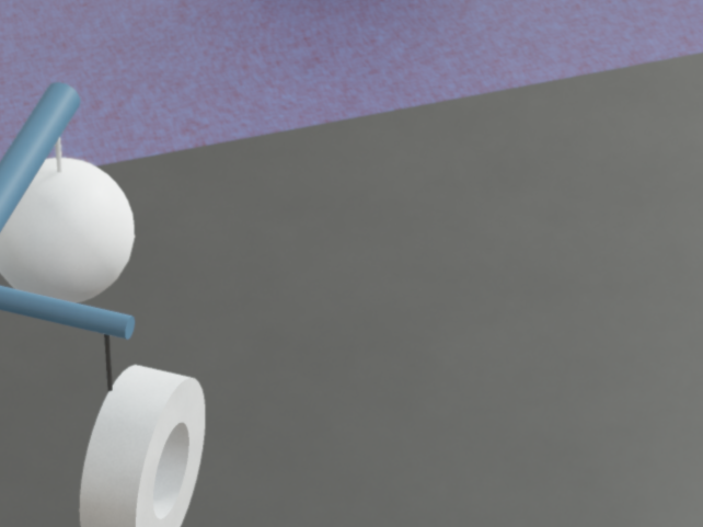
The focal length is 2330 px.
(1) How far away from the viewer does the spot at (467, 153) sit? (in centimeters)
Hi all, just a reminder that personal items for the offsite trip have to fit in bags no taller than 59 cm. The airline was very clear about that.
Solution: About 118 cm.
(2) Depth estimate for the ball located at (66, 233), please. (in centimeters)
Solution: I'd estimate 88 cm.
